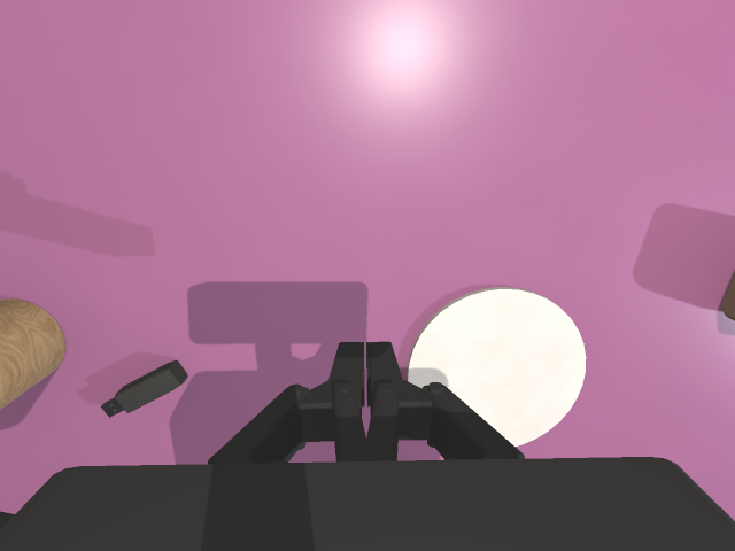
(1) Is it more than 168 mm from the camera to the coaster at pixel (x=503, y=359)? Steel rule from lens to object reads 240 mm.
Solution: Yep
